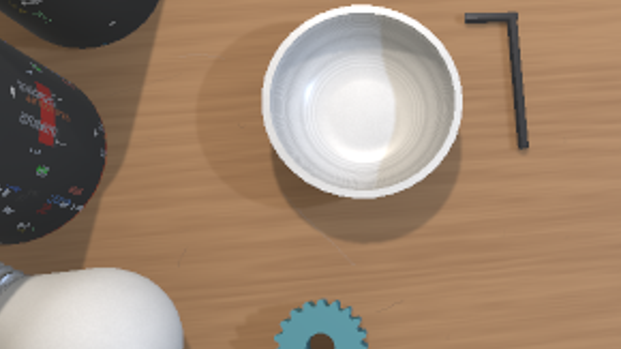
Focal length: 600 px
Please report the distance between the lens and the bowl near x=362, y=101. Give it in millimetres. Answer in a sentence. The bowl near x=362, y=101 sits 261 mm from the camera.
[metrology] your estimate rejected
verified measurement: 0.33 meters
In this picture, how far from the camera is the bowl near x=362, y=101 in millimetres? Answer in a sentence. Seen from the camera, the bowl near x=362, y=101 lies at a depth of 330 mm.
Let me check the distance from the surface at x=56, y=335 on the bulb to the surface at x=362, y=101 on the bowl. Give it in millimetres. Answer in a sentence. The 3D distance between the surface at x=56, y=335 on the bulb and the surface at x=362, y=101 on the bowl comes to 178 mm.
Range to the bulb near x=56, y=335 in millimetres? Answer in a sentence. The camera is separated from the bulb near x=56, y=335 by 261 mm.
